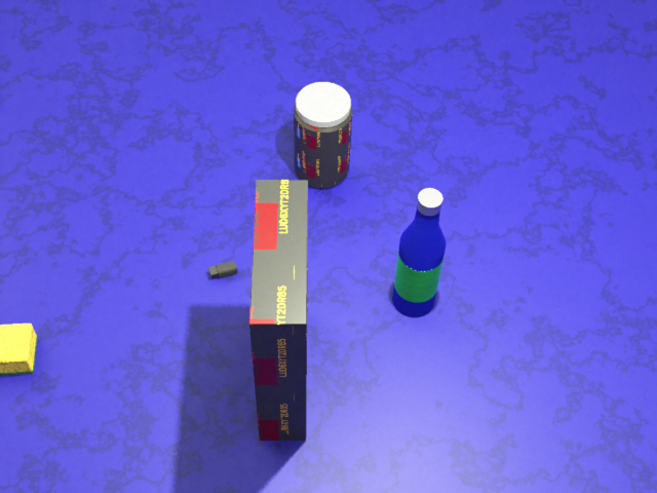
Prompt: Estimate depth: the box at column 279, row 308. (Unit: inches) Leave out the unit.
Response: 41.1

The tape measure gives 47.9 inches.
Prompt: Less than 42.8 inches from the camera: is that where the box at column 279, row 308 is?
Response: No.

